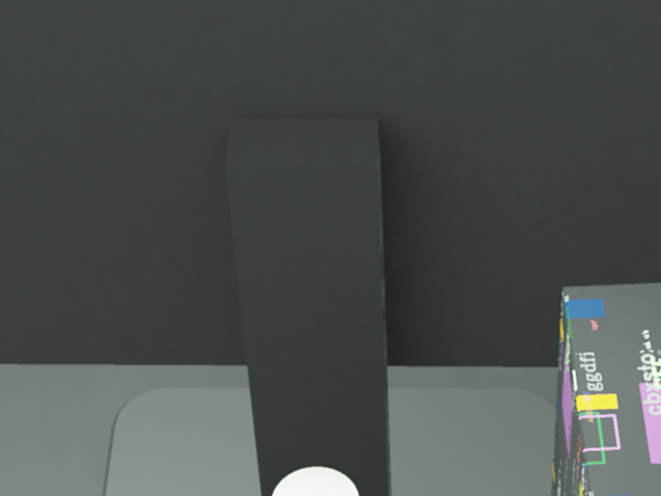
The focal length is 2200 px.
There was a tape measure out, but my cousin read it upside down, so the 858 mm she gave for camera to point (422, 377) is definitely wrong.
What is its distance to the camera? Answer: 1088 mm.
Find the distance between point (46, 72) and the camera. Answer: 804 mm.
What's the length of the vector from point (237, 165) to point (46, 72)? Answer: 78 mm.
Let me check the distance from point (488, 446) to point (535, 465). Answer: 25 mm.
